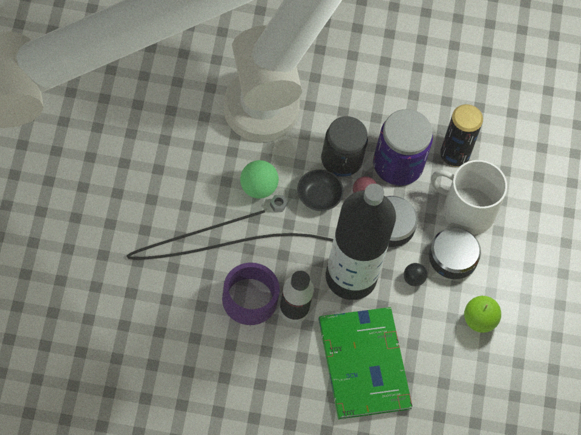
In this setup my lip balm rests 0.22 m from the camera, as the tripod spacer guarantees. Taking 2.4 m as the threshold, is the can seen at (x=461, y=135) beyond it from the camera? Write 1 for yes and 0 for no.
1
